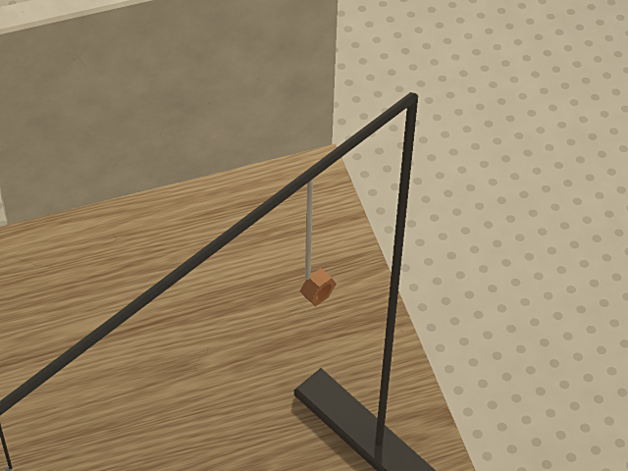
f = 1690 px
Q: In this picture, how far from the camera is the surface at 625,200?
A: 253 cm.
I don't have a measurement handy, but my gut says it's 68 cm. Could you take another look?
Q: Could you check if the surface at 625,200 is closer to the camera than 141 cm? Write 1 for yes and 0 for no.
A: 0
